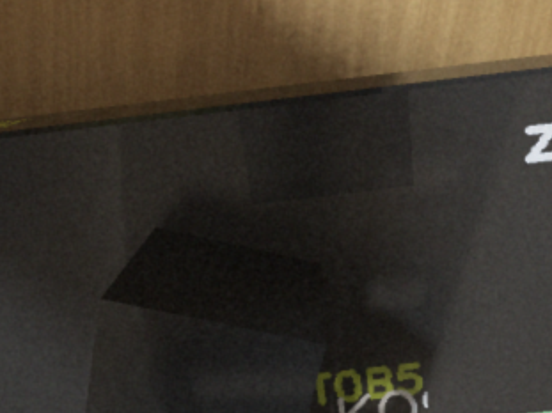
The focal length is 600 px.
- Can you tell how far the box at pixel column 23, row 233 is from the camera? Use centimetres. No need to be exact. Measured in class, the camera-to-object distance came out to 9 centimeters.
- 9 centimeters
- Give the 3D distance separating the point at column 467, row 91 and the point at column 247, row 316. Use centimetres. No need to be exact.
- 4 centimeters
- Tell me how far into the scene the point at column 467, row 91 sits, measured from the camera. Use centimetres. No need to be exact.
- 8 centimeters
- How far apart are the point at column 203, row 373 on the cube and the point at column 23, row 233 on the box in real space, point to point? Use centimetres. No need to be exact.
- 4 centimeters
